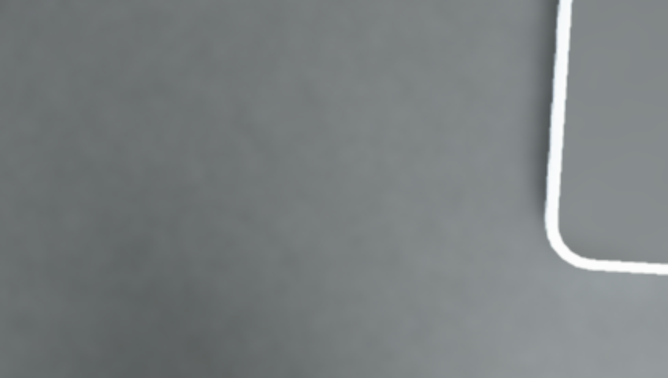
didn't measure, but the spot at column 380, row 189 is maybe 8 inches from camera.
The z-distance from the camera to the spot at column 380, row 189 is 9.1 inches.
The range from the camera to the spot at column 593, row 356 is 8.9 inches.
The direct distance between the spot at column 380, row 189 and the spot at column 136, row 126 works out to 2.4 inches.
